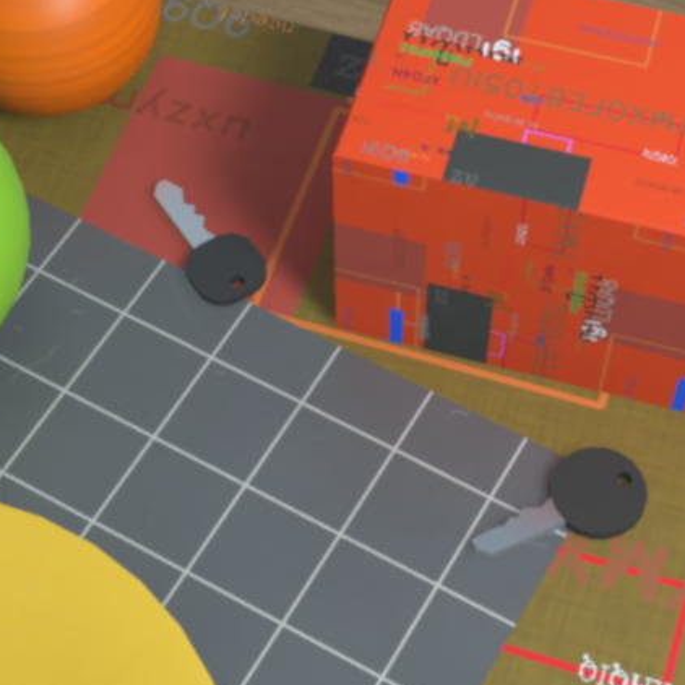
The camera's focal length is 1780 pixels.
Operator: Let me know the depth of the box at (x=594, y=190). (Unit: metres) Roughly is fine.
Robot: Roughly 0.42 m
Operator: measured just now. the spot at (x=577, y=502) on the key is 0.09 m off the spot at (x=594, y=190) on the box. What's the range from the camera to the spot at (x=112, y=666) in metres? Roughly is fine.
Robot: Roughly 0.44 m
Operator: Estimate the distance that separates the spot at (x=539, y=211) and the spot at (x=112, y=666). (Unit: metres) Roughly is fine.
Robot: Roughly 0.16 m
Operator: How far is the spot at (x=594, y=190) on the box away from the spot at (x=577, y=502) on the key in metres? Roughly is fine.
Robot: 0.09 m
